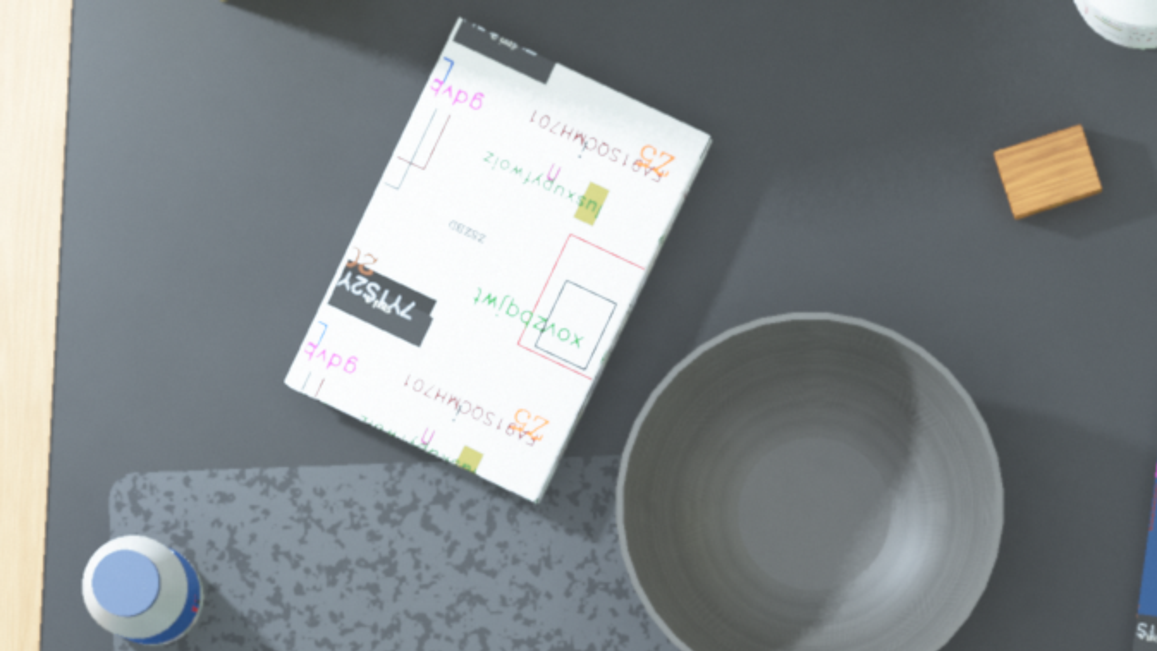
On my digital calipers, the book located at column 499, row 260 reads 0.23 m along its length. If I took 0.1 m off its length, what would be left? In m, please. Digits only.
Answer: 0.13
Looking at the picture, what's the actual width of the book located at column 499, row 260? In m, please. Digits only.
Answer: 0.16
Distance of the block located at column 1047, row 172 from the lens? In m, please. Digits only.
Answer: 5.71
